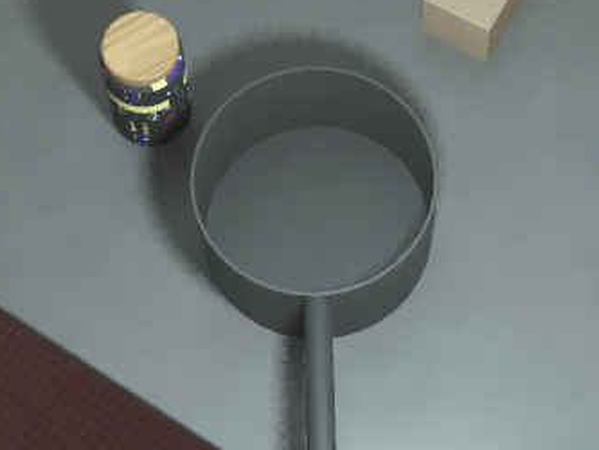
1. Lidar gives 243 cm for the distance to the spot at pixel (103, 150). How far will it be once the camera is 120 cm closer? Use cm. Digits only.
123
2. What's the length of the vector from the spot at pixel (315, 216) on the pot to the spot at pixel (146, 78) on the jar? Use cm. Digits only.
20
